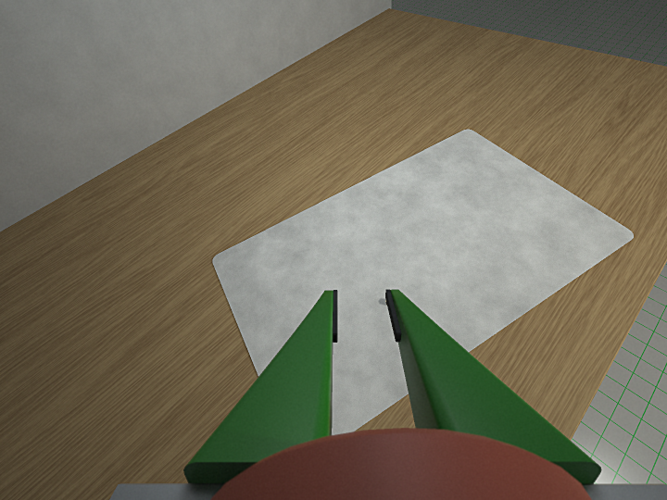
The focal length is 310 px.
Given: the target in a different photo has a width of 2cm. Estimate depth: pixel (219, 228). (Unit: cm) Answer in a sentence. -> That's 58cm.
